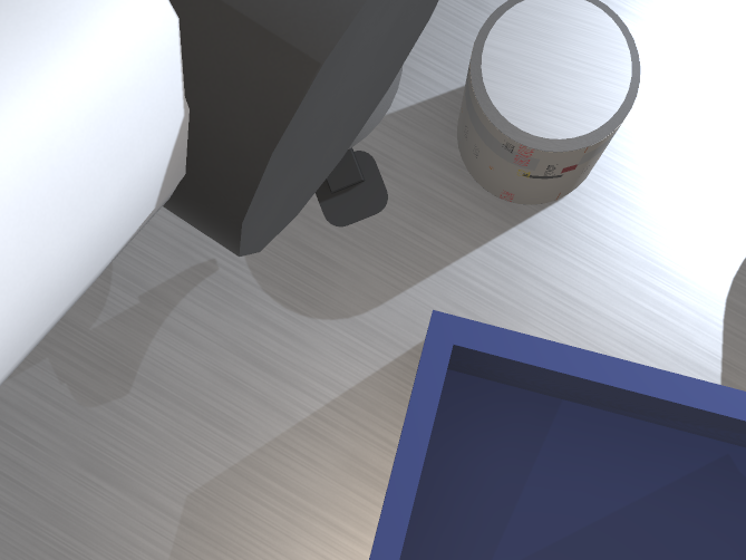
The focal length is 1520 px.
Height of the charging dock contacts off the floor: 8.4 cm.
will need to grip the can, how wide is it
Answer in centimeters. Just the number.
6.3
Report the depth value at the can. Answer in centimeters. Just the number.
58.3
